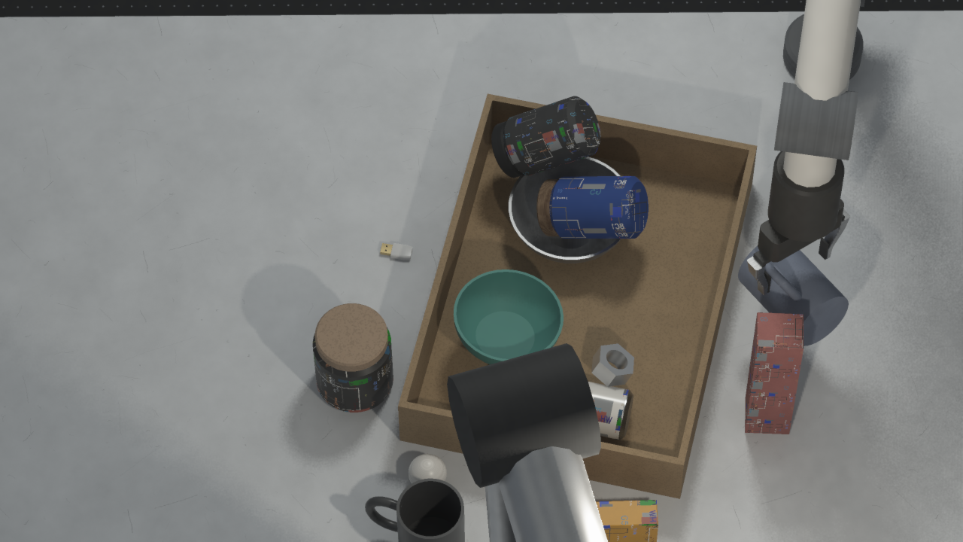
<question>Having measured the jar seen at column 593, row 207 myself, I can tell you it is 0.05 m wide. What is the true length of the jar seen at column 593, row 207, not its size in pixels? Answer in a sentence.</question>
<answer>Along its longest axis, the jar seen at column 593, row 207 measures 0.09 m.</answer>
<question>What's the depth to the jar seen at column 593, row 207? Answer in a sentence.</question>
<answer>The jar seen at column 593, row 207 sits 2.52 m from the camera.</answer>
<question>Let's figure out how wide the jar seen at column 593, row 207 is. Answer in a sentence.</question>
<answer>The true width of the jar seen at column 593, row 207 is 0.05 m.</answer>
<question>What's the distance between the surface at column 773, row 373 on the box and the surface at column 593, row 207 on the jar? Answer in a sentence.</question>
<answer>Measured in 3D, the distance from the surface at column 773, row 373 on the box to the surface at column 593, row 207 on the jar is 0.22 m.</answer>
